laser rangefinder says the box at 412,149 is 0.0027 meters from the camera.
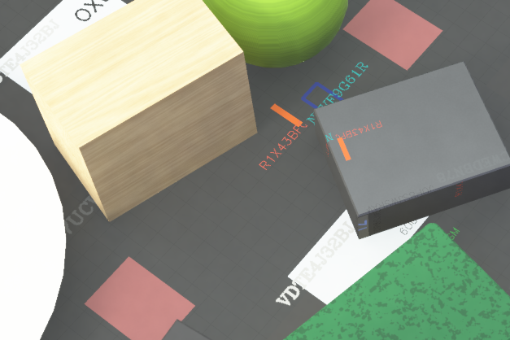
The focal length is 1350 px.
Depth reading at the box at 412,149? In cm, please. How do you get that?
0.0027 meters can't be right, so I'll go by the picture.
Actual size ≈ 8.9 cm
Opposite edges: (333, 175), (492, 121)
Apparent size = √((492 − 333)² + (175 − 121)²) = 168 px
Distance from the camera = focal length × actual size / apparent size = 1350 × 8.9 / 168 = 71.5 cm
